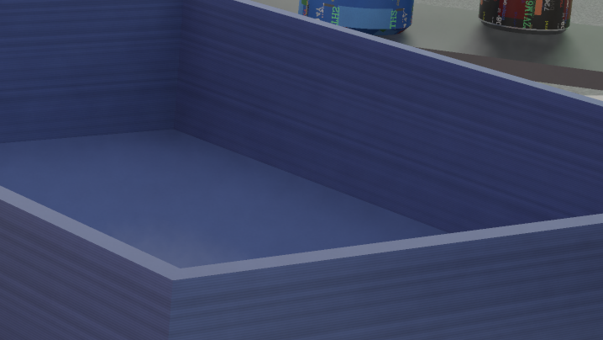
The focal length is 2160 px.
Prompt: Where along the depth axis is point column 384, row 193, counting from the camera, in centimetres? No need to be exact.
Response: 59 cm.

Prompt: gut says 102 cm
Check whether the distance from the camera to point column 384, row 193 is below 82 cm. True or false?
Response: True.

